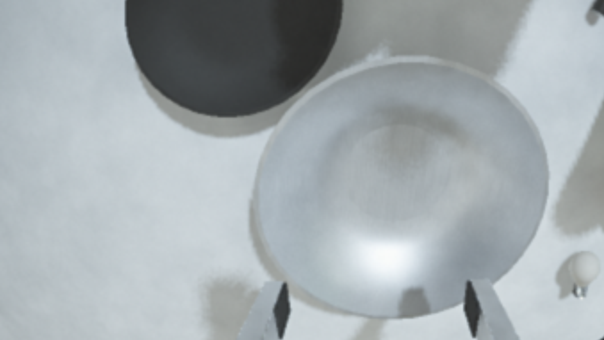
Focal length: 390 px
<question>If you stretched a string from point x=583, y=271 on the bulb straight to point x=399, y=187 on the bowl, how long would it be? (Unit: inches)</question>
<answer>6.5</answer>
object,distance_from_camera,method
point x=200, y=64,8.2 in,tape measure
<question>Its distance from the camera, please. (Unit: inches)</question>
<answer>8.2</answer>
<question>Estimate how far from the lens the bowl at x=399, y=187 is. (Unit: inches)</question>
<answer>9.1</answer>
